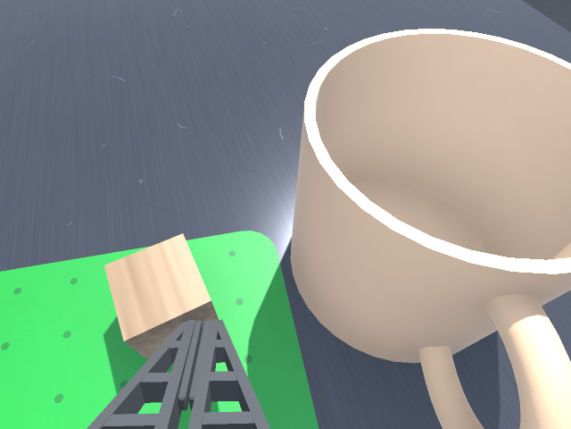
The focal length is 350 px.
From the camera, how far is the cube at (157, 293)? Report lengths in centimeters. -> 11.5 cm, roughly.
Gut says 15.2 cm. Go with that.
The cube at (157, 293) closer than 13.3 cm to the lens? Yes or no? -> yes
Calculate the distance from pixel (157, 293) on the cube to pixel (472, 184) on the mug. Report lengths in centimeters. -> Just about 13.6 cm.
